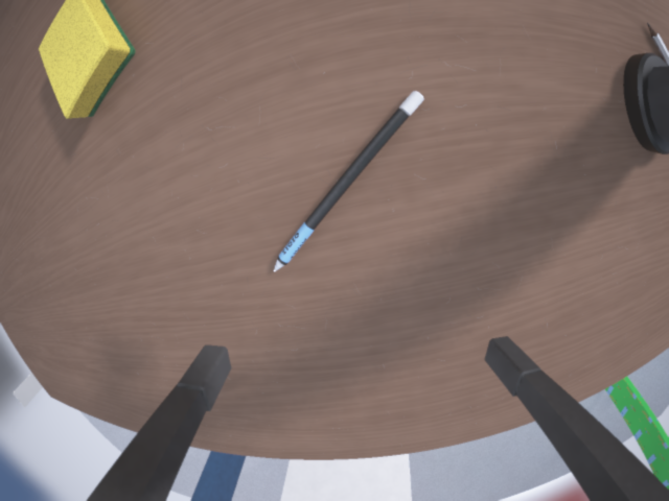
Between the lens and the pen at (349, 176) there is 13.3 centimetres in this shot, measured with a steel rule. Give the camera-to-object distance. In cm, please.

13.3 centimeters

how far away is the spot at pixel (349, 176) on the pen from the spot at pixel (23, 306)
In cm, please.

approximately 54 centimeters

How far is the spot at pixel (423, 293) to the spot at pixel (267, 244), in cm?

approximately 9.8 centimeters

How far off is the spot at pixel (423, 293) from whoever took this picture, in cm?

approximately 16.2 centimeters

